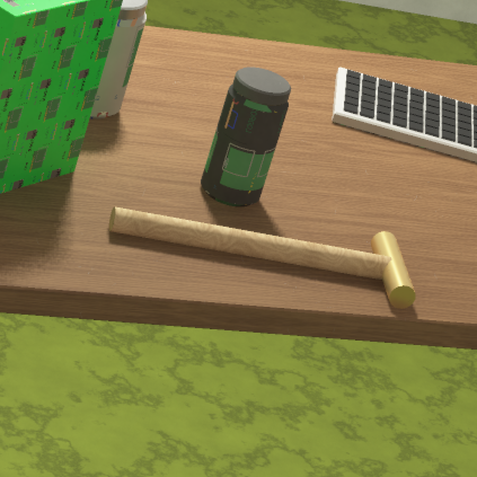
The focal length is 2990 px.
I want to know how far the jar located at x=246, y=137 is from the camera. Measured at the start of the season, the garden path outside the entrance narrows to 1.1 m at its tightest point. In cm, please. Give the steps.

True size ≈ 14.4 cm
Edge pixels: (226, 204), (266, 70)
Size in pixels = sqrt((266 - 226)^2 + (204 - 70)^2) = 140 px
Depth = focal length * true size / size in pixels = 2990 * 14.4 / 140 = 307.5 cm
